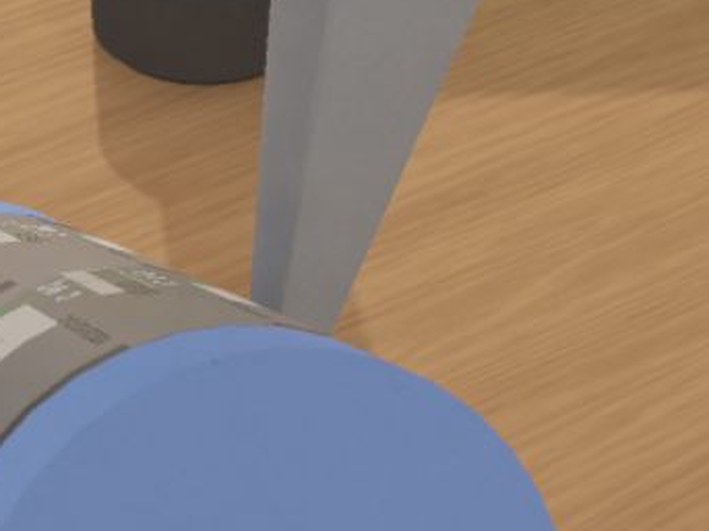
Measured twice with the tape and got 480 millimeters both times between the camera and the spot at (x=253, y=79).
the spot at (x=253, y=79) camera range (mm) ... 480
